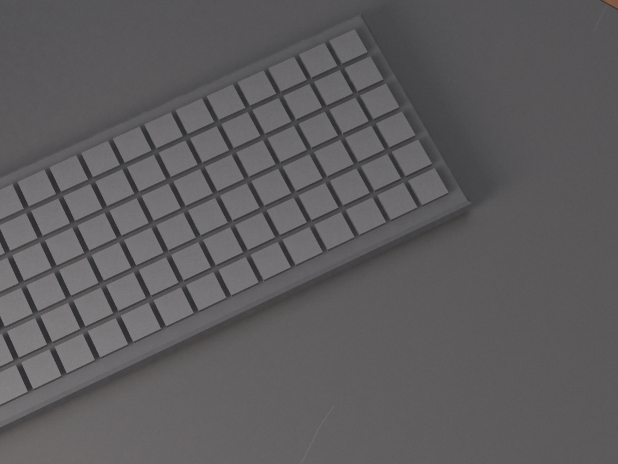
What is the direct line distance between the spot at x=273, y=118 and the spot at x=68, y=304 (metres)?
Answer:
0.152 meters
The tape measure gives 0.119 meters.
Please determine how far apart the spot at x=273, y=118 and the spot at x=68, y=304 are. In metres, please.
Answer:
0.119 meters
